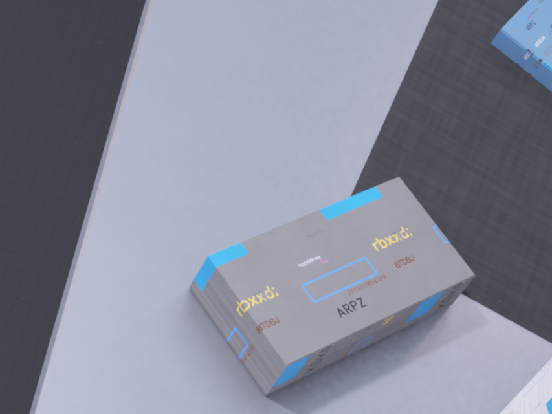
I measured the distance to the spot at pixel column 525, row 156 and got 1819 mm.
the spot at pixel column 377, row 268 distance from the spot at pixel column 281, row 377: 148 mm
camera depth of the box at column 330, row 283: 1556 mm
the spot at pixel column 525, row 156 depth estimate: 1819 mm
